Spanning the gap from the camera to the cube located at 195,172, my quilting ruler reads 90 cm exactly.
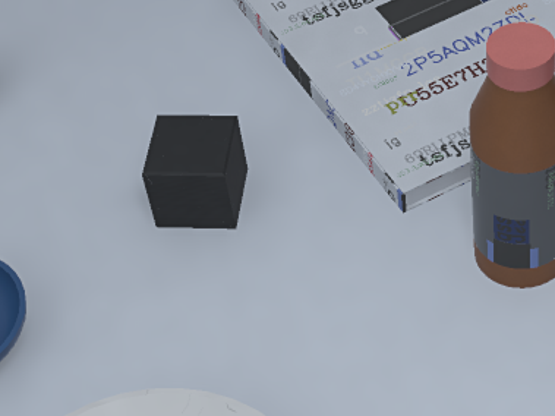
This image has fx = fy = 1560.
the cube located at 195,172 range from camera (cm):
90
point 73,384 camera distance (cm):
87.1
